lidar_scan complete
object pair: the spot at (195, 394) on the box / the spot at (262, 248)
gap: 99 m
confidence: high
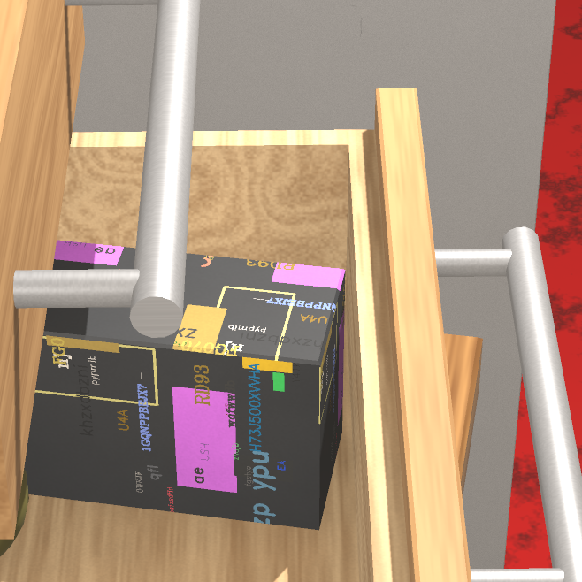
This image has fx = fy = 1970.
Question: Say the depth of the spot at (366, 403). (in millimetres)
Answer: 486mm.

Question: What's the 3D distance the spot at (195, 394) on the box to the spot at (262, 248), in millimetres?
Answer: Roughly 99mm. The 99 m figure must have the wrong number or unit.

